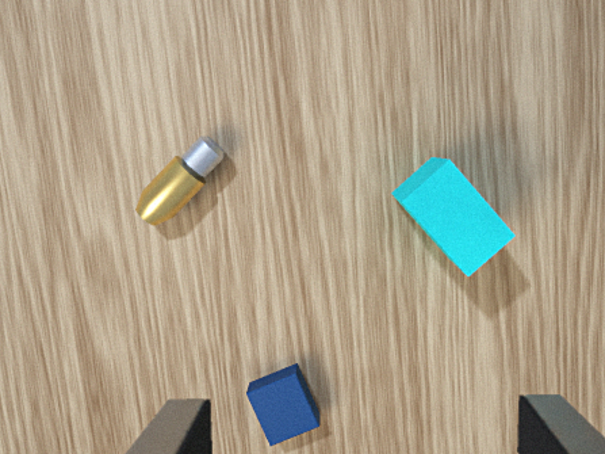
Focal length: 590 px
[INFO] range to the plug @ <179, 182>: 9 inches
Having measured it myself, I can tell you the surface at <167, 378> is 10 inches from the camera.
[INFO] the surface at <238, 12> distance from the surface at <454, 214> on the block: 4 inches
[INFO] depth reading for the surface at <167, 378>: 10 inches
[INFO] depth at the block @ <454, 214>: 8 inches
